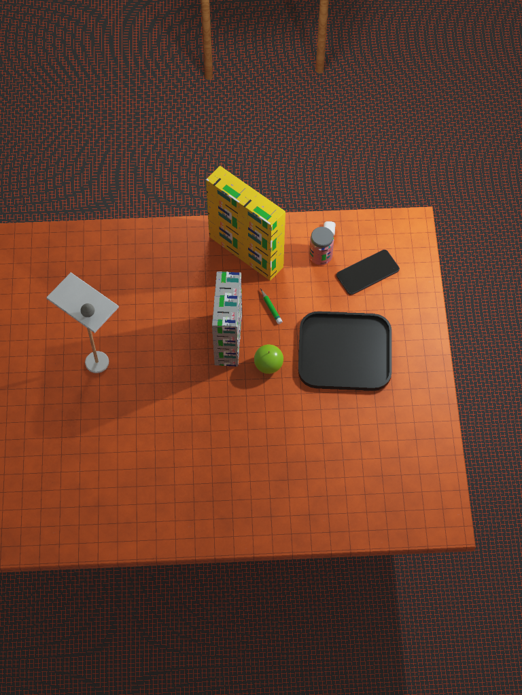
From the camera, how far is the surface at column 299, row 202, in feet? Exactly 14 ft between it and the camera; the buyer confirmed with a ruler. 14 ft
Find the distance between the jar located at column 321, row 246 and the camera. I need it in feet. 11 ft
